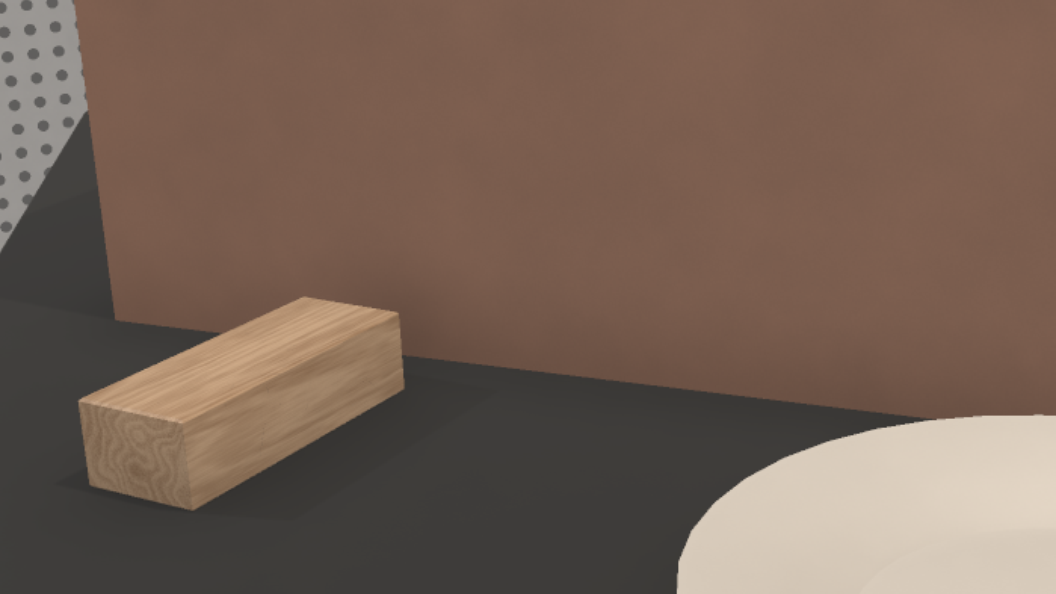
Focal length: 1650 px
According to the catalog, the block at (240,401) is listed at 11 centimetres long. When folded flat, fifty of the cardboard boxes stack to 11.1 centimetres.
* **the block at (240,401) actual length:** 11 centimetres
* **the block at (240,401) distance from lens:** 49.3 centimetres
